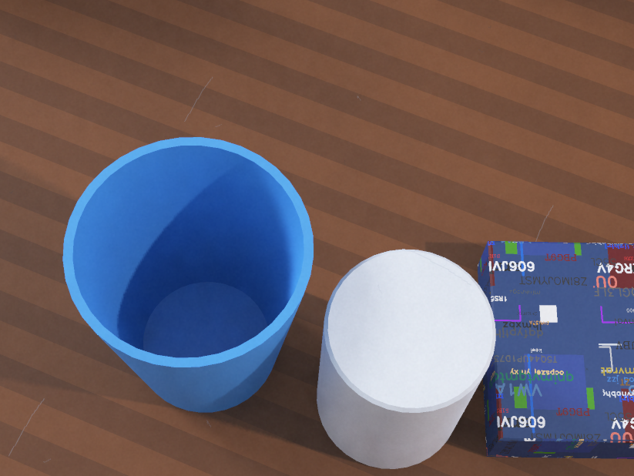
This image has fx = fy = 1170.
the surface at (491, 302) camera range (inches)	17
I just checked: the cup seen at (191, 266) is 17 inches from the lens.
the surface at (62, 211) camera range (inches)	18
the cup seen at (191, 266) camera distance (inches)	17
